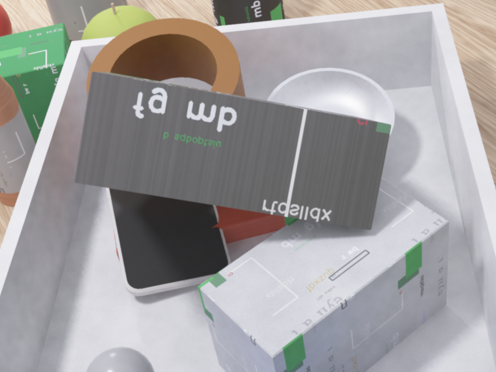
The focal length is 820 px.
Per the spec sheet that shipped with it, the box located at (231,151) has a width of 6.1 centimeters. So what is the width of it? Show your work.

Physical size = 6.1 cm (your figure)
So the width is 6.1 cm.
